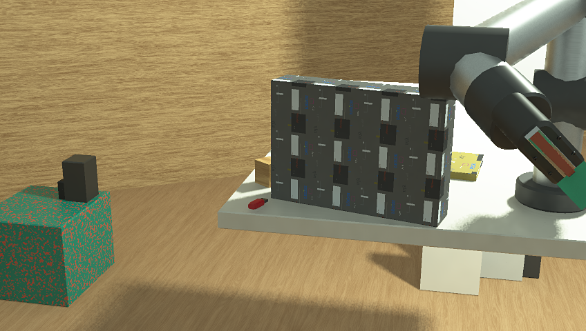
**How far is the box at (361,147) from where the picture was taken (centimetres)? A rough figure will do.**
Approximately 111cm.

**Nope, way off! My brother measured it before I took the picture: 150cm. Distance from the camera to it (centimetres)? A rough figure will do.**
150cm.

